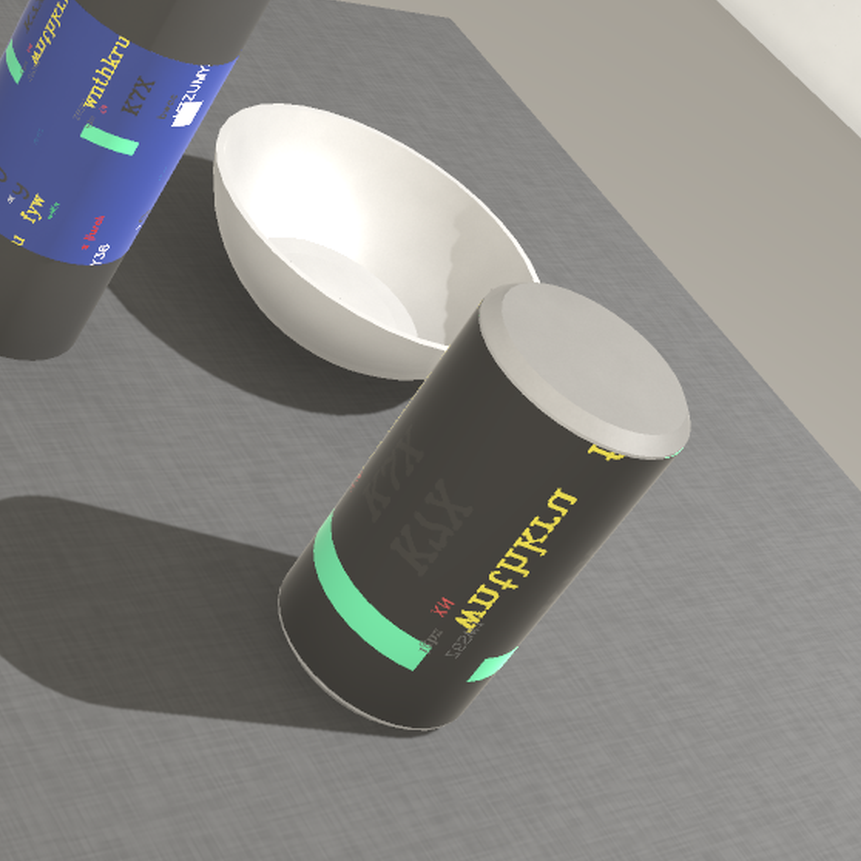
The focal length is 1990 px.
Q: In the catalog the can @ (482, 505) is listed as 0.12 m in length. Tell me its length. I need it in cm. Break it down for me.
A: True span = 12.0 cm, as given
No estimate is needed, so the answer is 12.0 cm.
